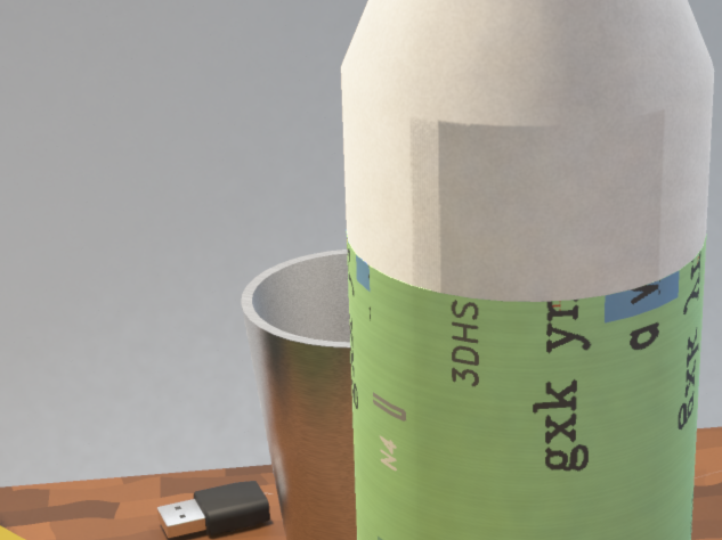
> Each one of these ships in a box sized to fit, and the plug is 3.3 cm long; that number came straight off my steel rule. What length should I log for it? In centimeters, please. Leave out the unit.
3.3
